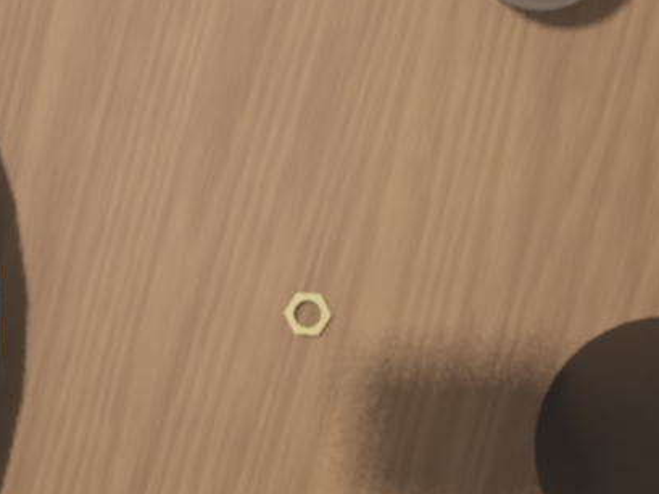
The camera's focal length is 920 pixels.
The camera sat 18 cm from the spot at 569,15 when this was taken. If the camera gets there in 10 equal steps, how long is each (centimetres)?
1.8 cm
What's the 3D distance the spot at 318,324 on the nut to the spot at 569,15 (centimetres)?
7.6 cm
